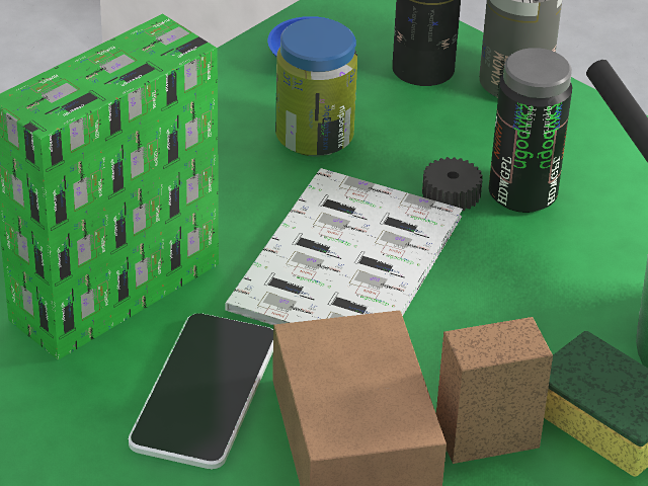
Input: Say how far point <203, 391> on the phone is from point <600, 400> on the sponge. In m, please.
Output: 0.31 m
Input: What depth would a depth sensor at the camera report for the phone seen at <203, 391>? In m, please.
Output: 1.53 m
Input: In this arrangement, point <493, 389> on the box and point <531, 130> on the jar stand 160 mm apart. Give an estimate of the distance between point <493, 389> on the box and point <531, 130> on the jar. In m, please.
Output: 0.16 m
